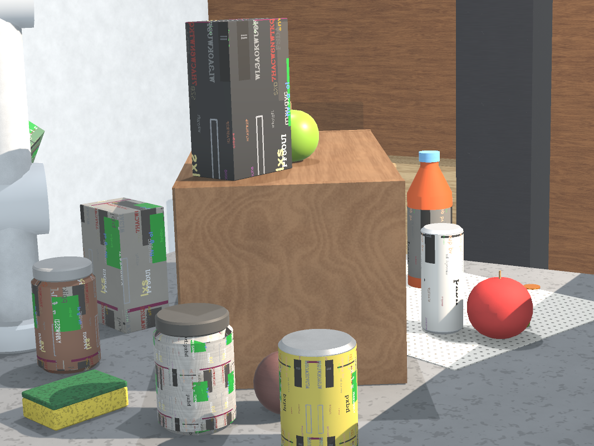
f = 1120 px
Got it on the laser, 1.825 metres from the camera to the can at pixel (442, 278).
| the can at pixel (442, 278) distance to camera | 1.825 metres. |
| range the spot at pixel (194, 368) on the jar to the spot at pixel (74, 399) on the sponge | 0.187 metres. |
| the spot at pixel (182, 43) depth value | 6.226 metres. |
